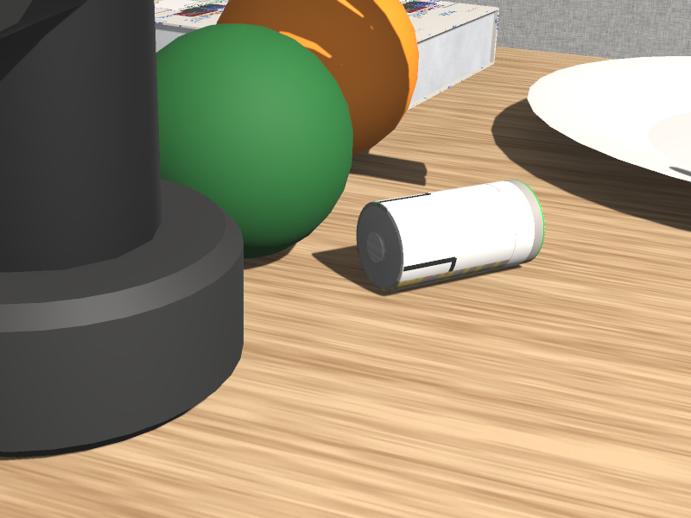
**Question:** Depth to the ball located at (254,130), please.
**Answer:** ~0.268 m.

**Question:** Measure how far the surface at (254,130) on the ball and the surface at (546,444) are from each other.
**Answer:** ~0.111 m.

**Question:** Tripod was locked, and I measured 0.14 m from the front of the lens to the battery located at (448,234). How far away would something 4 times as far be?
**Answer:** 0.56 m.

